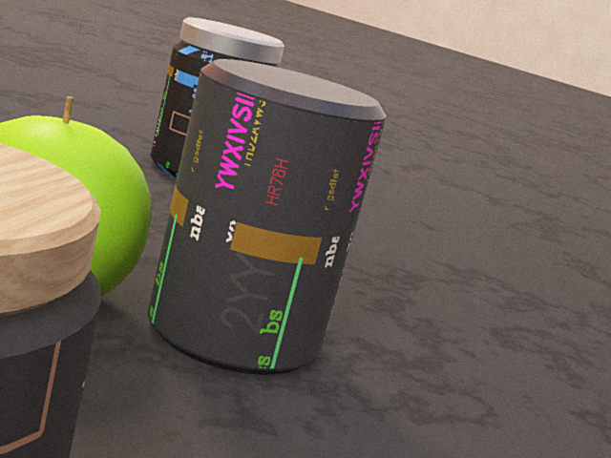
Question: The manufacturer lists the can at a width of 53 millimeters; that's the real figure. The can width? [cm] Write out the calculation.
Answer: Real size = 5.3 cm (as stated)
No estimate is needed, so the answer is 5.3 cm.
